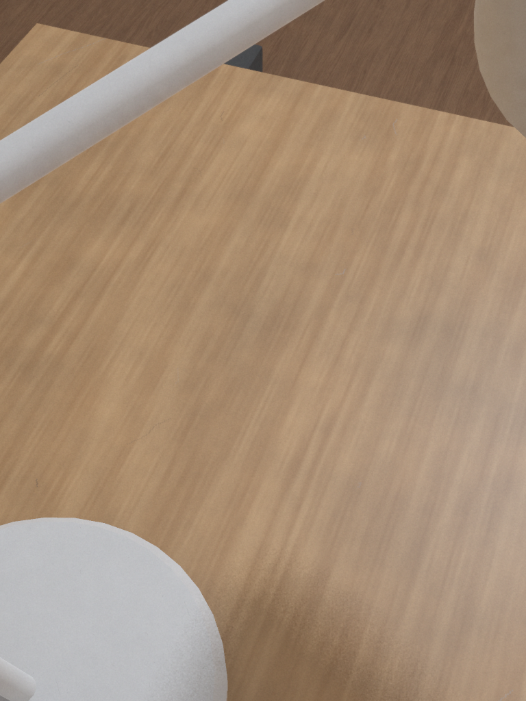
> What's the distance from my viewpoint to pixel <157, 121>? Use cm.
Estimated at 67.3 centimeters.
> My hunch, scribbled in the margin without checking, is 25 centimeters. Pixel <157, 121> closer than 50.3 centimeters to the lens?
no
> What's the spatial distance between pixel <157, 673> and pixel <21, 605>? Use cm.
My estimate is 6.7 centimeters.
